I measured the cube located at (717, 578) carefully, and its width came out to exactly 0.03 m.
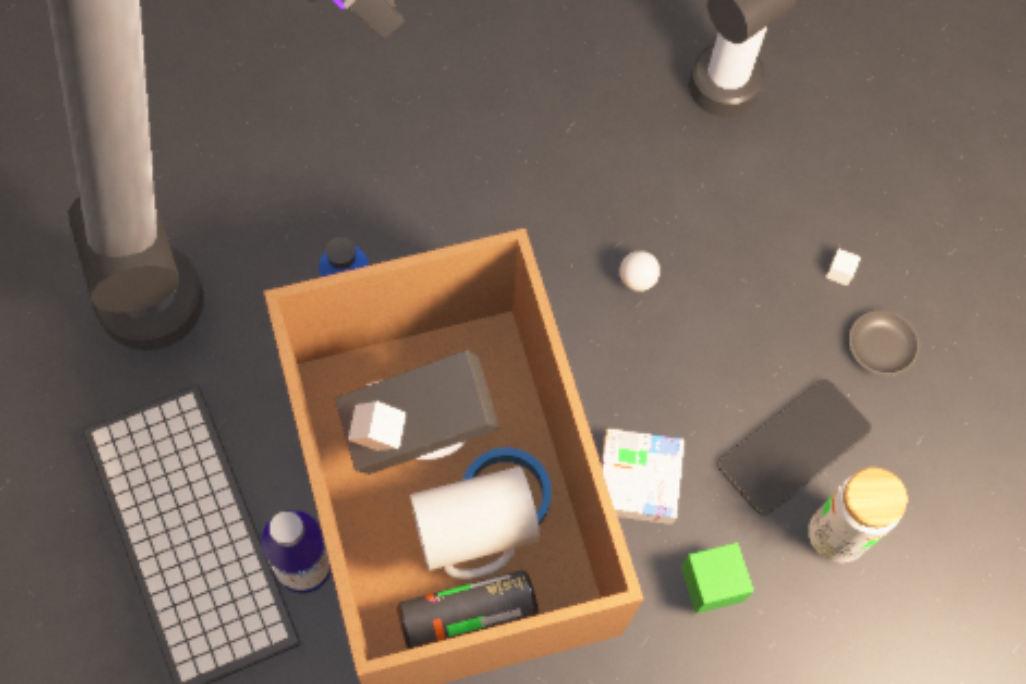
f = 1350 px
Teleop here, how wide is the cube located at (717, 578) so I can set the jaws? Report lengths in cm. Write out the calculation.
Physical size ≈ 3.0 cm, as given
No estimate is needed, so the answer is 3.0 cm.
